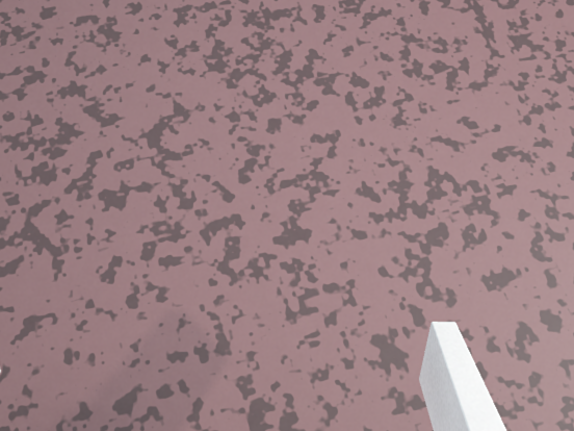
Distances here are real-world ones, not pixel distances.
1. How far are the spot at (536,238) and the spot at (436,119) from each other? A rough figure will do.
approx. 6 cm
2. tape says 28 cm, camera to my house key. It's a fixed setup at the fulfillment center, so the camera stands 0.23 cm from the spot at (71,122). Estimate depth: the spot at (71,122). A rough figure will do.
That 0.23 cm doesn't fit this picture. I'd estimate 24 cm.
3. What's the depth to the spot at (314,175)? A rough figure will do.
approx. 24 cm
